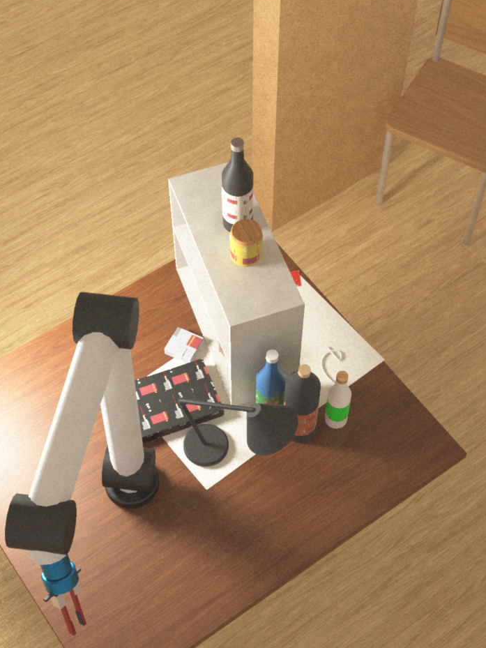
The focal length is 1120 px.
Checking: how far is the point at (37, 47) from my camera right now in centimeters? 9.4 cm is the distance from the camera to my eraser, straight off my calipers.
Approx. 489 cm

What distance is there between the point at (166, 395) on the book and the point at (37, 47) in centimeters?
Approx. 247 cm

